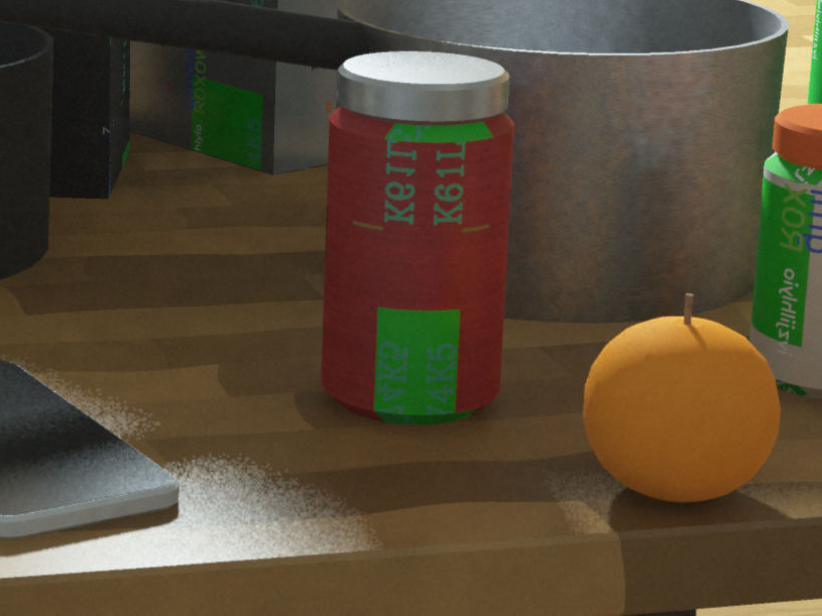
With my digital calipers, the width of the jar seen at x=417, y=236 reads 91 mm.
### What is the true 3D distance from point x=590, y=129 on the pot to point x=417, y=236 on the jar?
211 mm

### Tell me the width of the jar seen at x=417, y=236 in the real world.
91 mm

